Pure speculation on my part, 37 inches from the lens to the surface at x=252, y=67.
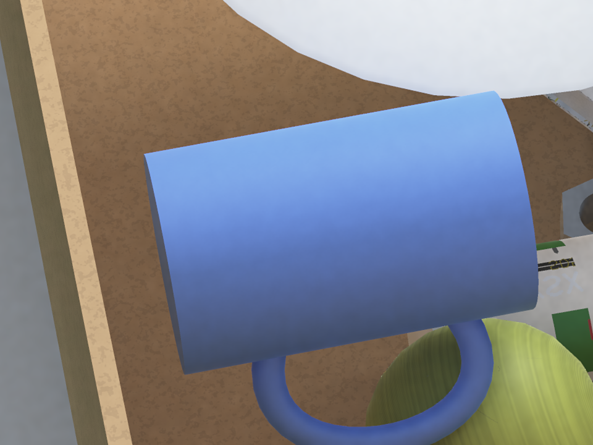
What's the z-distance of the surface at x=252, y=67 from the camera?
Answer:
46.6 inches.
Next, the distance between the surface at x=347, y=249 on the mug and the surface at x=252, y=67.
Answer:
11.1 inches.
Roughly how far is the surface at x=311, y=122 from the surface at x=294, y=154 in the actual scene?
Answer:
9.7 inches.
